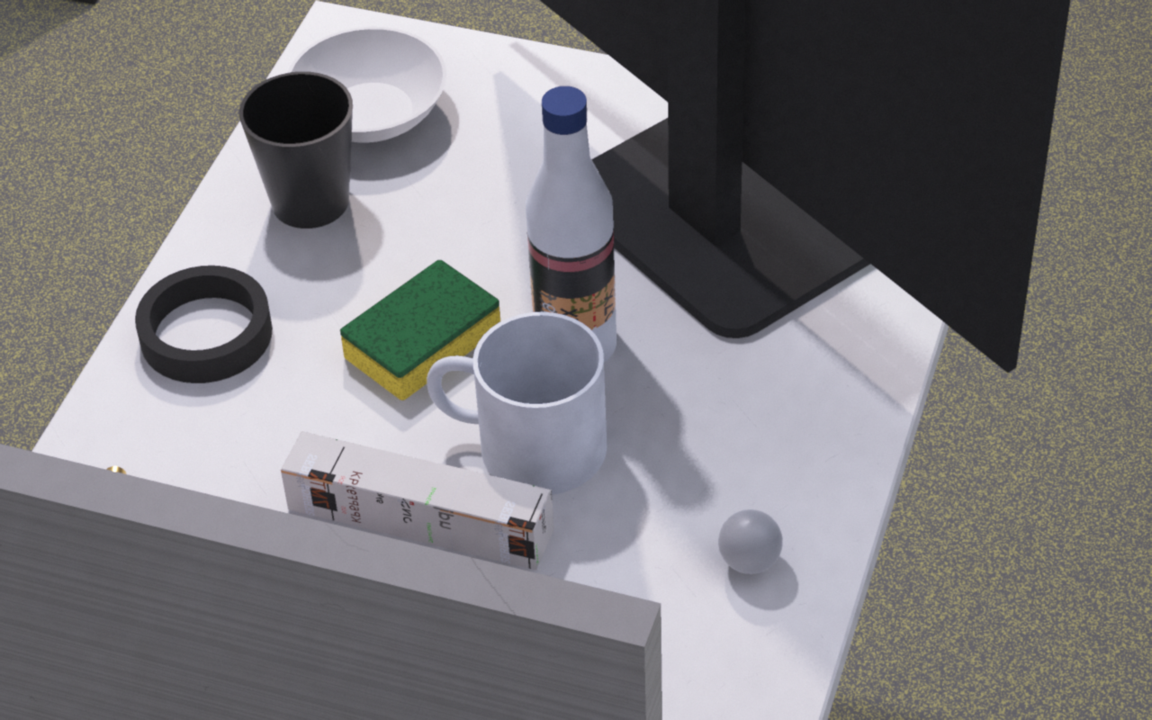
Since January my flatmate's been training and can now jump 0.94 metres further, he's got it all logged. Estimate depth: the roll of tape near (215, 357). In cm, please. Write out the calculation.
Actual span: about 9.6 cm
Edge pixels: (138, 336), (269, 312)
Span in the image = sqrt((269 - 138)^2 + (336 - 312)^2) = 133 px
Focal length: about 2410 px
Distance = focal length * actual span / span in the image = 2410 * 9.6 / 133 = 174.0 cm
